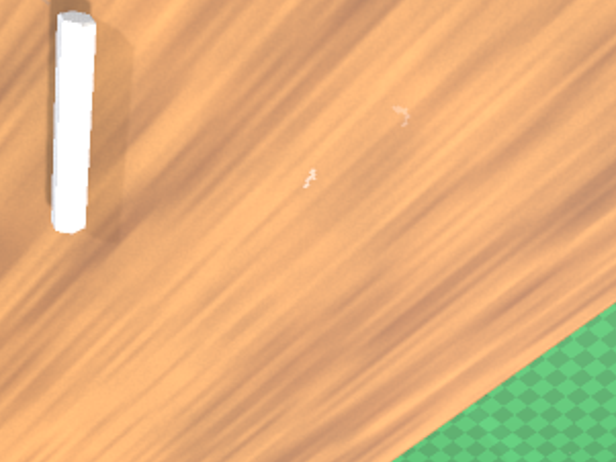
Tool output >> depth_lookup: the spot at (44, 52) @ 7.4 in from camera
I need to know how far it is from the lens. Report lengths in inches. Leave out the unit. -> 7.4
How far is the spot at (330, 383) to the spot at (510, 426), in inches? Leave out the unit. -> 41
